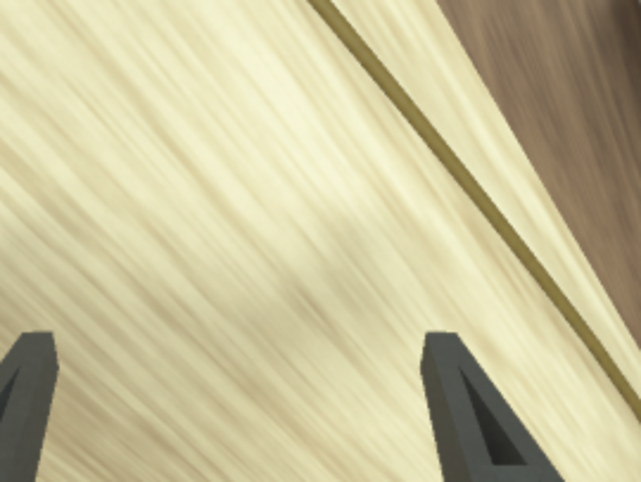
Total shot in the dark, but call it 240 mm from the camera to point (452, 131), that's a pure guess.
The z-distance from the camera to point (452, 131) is 165 mm.
